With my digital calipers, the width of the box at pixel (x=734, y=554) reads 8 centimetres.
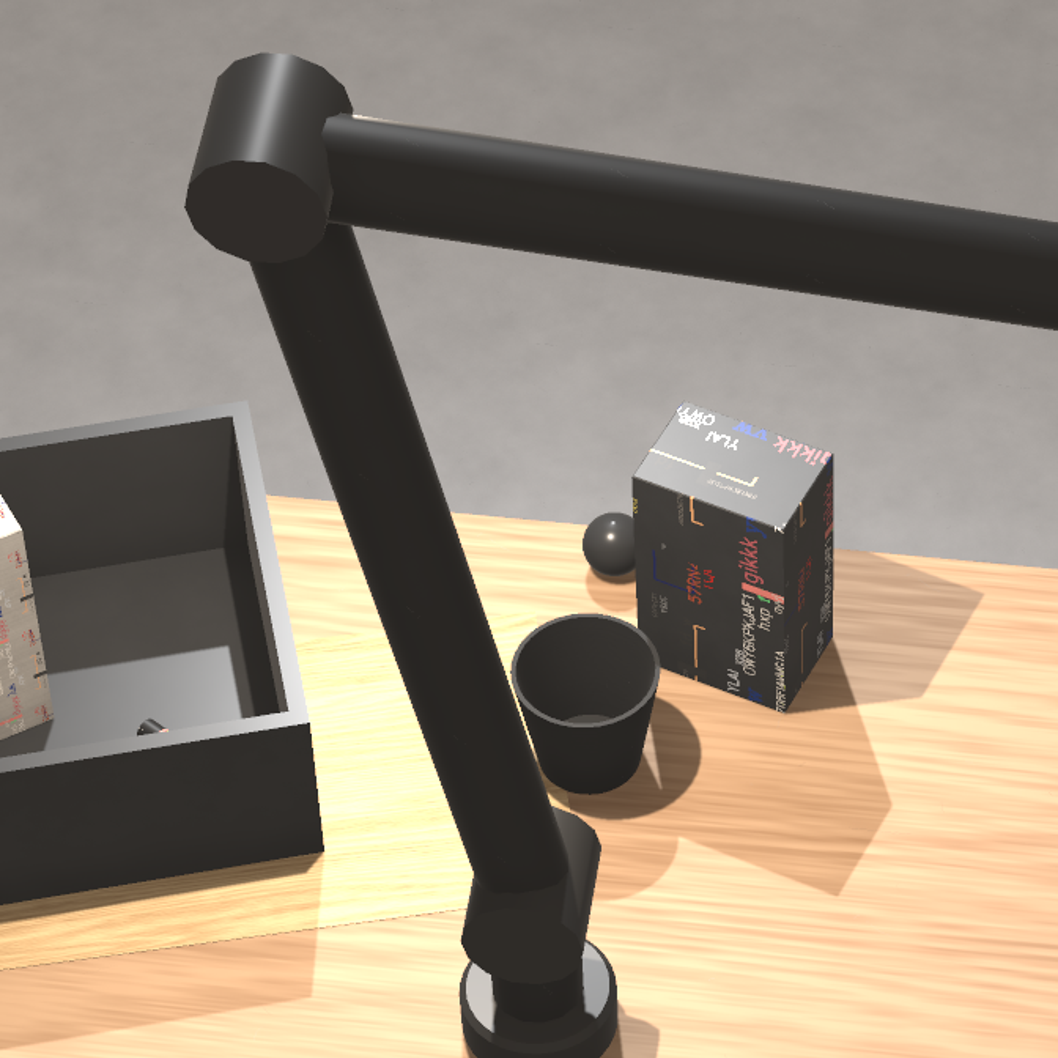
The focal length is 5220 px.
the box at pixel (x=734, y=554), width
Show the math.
Actual size = 8.0 cm (given)
There's nothing to calculate: the width is 8.0 cm.
